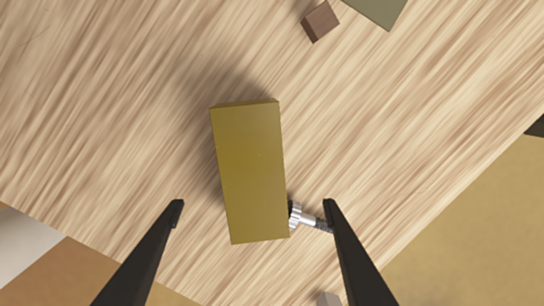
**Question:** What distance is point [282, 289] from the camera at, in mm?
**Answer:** Approx. 284 mm.

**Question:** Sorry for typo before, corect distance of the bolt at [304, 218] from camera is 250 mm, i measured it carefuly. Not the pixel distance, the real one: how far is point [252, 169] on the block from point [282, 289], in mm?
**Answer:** Approx. 192 mm.

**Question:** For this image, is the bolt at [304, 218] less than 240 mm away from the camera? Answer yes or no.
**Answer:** No.

